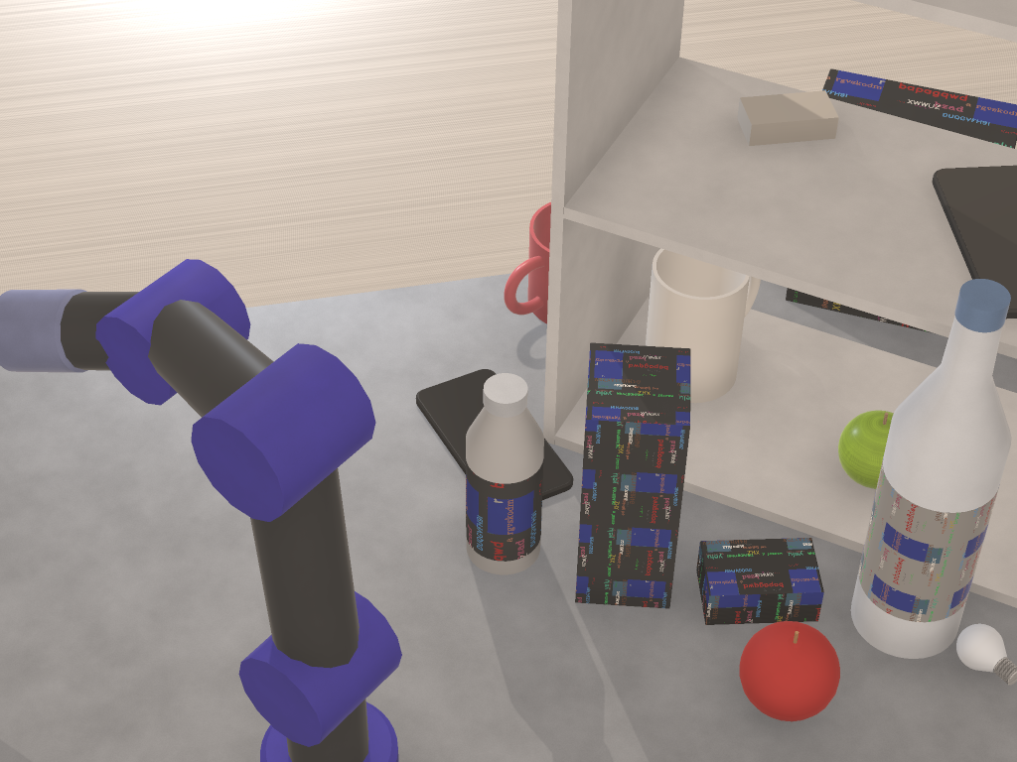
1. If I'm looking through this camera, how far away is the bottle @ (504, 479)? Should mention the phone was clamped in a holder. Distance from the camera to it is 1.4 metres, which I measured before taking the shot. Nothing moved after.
1.4 metres
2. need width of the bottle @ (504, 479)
0.06 metres
